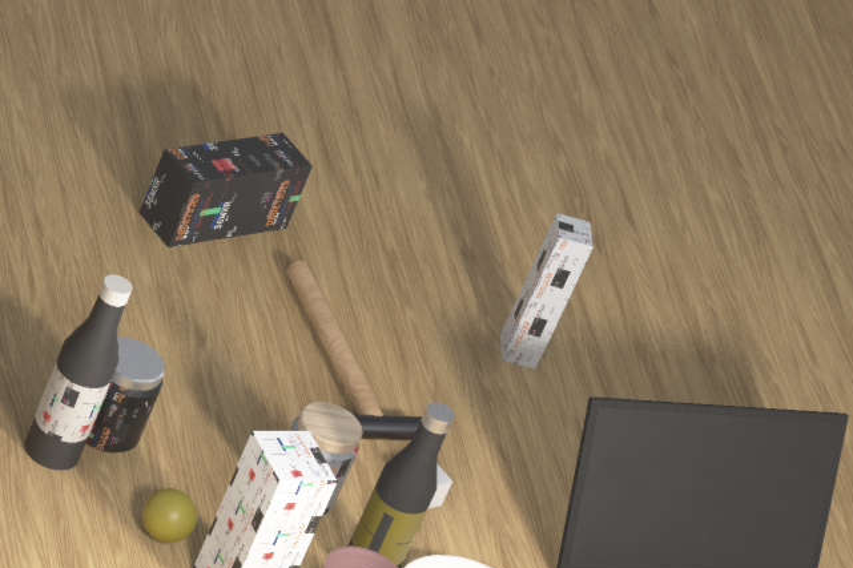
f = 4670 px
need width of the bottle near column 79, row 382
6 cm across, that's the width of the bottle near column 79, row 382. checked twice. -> 6 cm wide.
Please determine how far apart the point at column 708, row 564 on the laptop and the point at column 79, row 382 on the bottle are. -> 77 cm
